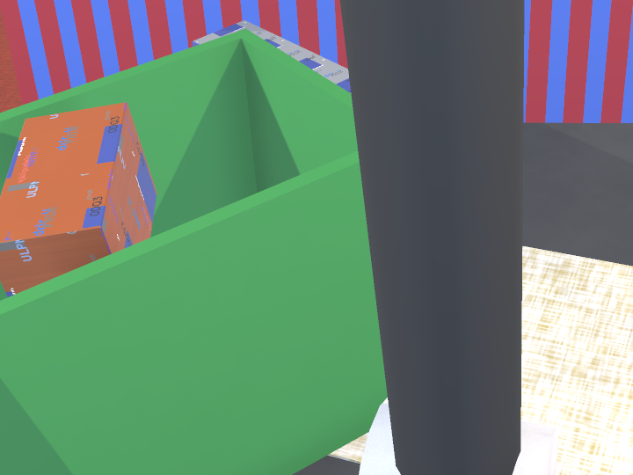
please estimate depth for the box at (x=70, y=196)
roughly 679 mm
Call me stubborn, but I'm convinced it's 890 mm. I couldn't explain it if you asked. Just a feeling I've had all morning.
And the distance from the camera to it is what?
roughly 679 mm
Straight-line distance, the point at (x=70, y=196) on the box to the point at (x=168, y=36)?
roughly 764 mm
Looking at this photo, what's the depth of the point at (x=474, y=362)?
roughly 501 mm
